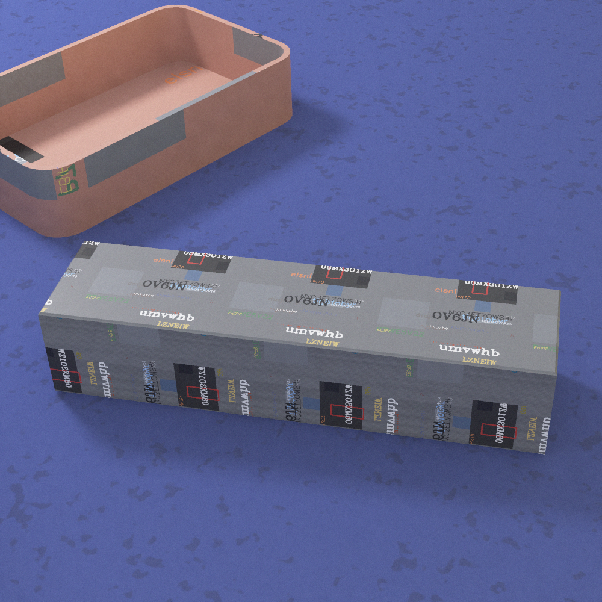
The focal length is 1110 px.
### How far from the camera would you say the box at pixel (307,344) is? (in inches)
14.4 in

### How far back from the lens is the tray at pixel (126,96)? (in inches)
22.7 in

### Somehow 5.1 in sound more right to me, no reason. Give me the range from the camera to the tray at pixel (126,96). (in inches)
22.7 in

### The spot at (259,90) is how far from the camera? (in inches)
21 in

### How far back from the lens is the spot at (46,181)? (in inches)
18.3 in

